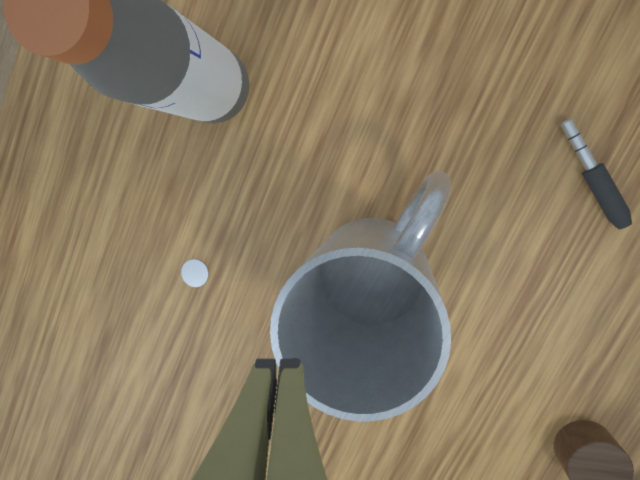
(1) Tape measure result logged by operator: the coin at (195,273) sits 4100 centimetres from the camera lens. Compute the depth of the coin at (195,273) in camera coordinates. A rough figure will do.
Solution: I think there's been a mix-up: it looks like 31 centimetres, not 4100 centimetres.
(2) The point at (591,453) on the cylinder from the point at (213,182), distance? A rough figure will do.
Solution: 27 centimetres
